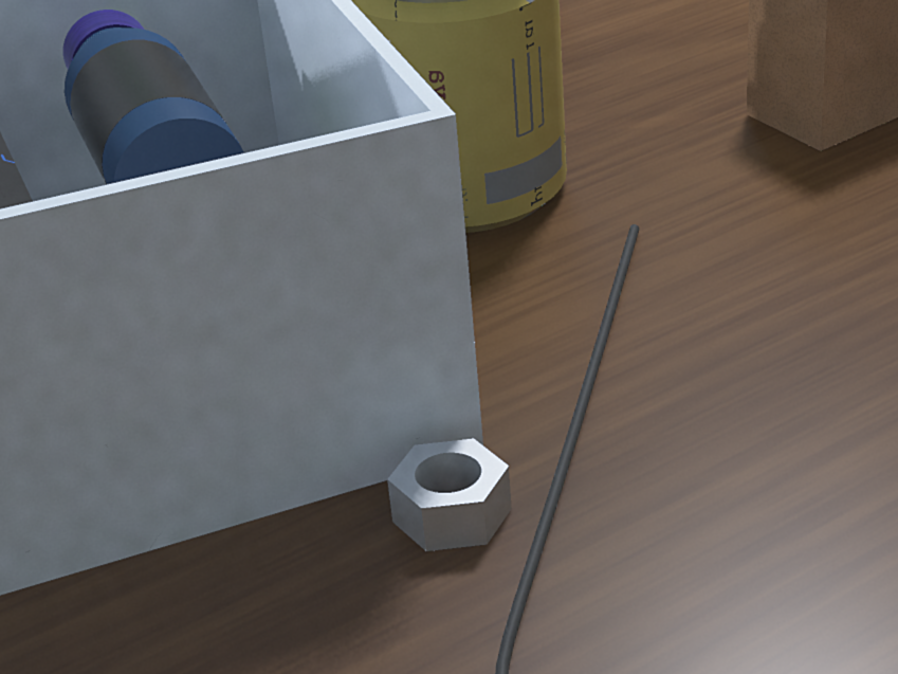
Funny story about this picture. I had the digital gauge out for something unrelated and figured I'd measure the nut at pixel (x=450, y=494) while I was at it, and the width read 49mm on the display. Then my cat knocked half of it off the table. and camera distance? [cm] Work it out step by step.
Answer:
Real span = 4.9 cm (from the question)
Edge pixels: (391, 501), (509, 488)
Apparent span = sqrt((509 - 391)^2 + (501 - 488)^2) = 119 px
Focal length ≈ 1850 px
Distance from the camera = focal length * real span / apparent span = 1850 * 4.9 / 119 = 76.2 cm
